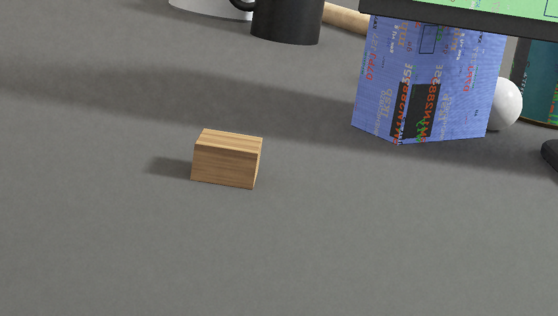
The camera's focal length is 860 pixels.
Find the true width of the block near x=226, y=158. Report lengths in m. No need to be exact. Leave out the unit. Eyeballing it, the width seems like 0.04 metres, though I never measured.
0.03
